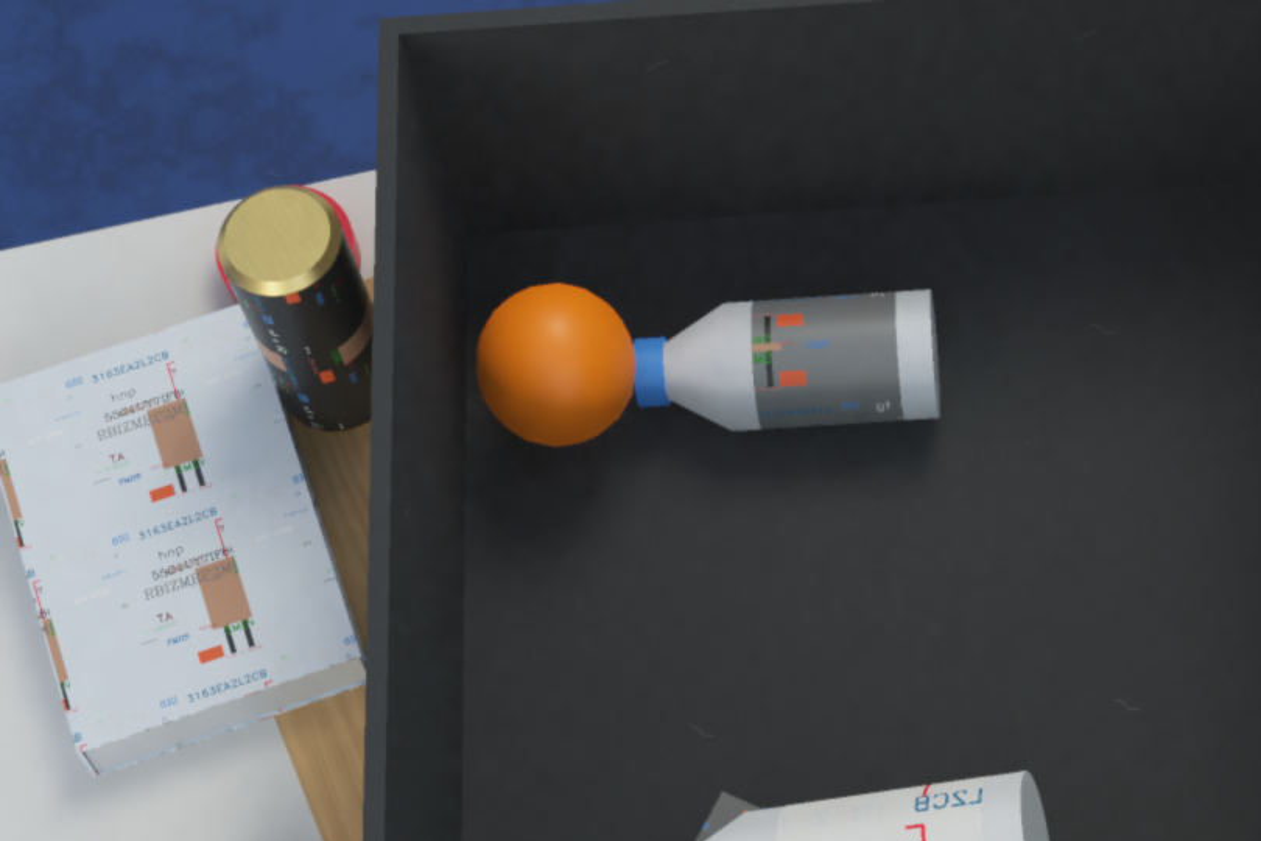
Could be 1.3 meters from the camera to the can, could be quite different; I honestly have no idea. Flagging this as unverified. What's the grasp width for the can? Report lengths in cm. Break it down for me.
Depth ≈ 171.1 cm
Edges: (252, 331), (365, 286)
Size in pixels = √((365 - 252)² + (331 - 286)²) = 122 px
Focal length ≈ 4000 px
Physical size = depth · size in pixels / focal length = 171.1 · 122 / 4000 = 5.2 cm
